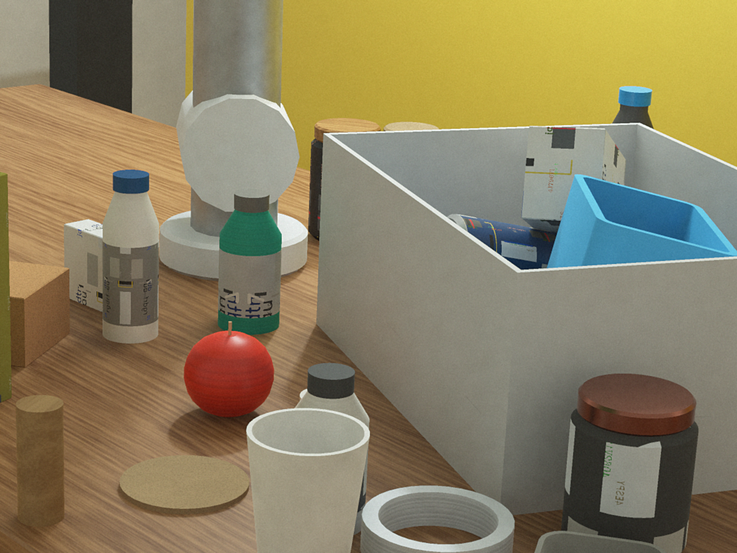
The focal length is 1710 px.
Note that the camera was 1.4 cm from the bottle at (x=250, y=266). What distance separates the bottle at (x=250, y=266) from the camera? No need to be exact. 1.4 cm can't be right. It looks like about 1.44 m.
